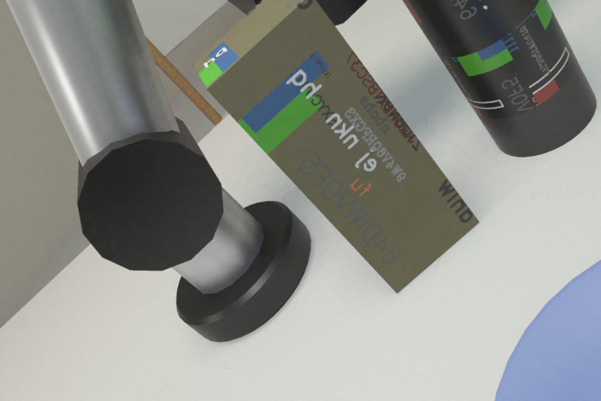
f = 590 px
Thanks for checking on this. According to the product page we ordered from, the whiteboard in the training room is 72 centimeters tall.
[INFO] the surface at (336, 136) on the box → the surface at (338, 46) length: 5 centimeters
